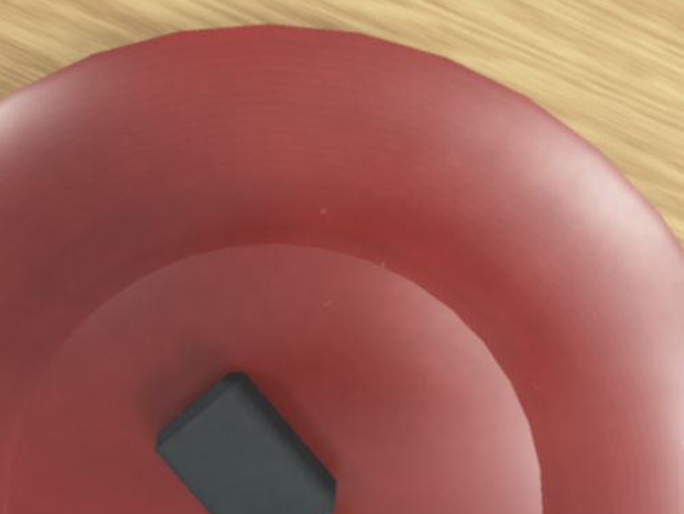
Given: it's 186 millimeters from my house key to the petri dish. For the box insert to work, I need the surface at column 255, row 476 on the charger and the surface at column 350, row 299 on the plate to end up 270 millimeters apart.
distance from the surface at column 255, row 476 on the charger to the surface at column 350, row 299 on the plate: 50 millimeters.
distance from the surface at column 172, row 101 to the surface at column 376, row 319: 76 millimeters.
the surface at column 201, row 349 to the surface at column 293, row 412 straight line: 30 millimeters.
